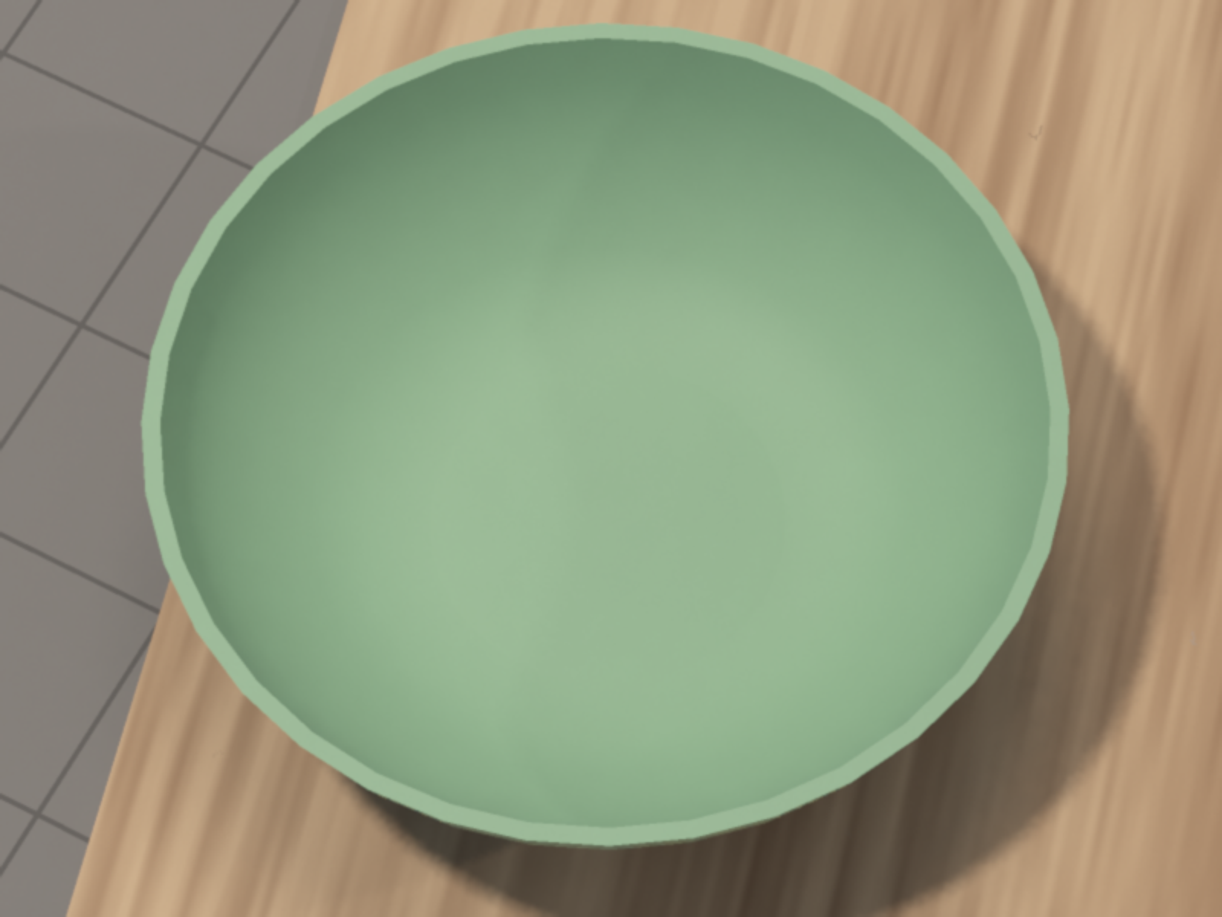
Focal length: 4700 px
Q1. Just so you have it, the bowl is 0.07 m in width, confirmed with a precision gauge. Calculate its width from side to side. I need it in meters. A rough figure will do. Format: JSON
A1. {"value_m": 0.07}

